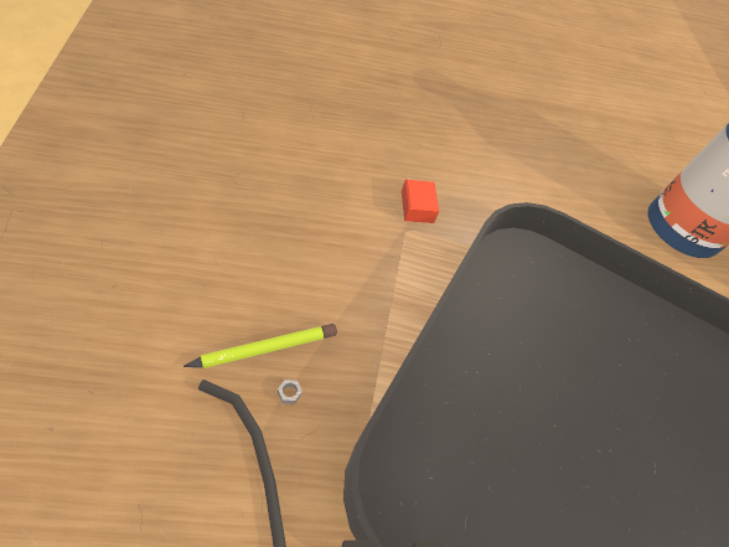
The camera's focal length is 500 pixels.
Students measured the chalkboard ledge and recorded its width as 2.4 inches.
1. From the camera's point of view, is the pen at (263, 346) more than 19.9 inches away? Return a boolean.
false
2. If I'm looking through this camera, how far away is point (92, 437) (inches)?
Estimated at 10.8 inches.
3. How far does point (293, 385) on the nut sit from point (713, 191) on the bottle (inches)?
approx 13.8 inches
